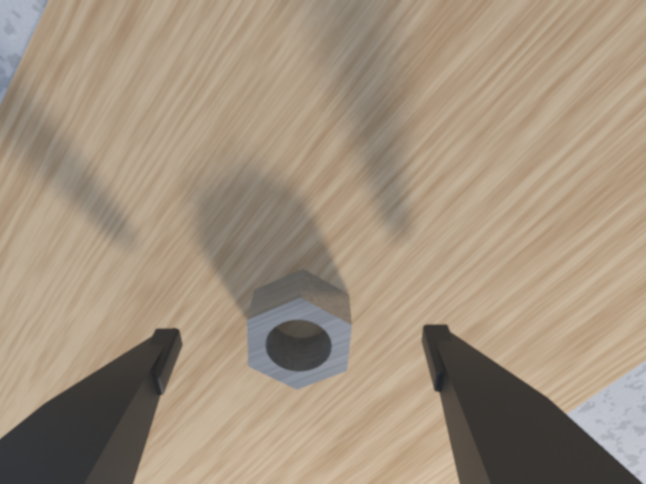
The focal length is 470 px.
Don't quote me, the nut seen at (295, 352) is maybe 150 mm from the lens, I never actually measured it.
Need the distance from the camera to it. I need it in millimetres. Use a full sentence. The scene depth at the nut seen at (295, 352) is 159 mm.
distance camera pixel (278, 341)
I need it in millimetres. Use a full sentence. Measured from the camera, pixel (278, 341) is 159 mm away.
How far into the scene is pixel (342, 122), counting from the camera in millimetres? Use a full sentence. The z-distance from the camera to pixel (342, 122) is 130 mm.
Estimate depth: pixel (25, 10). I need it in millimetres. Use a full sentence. The distance between the lens and pixel (25, 10) is 117 mm.
